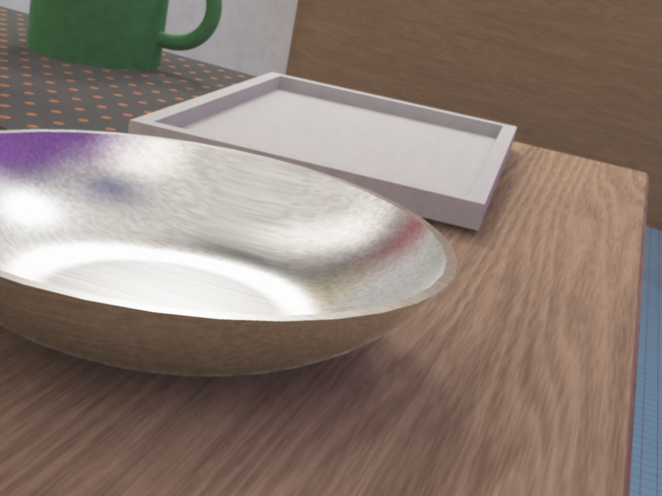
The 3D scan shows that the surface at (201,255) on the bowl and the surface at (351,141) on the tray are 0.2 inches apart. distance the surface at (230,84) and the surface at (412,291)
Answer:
15.8 inches.
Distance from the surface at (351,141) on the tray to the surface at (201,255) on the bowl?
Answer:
About 8.8 inches, going by the photo. Is 0.2 inches a typo?
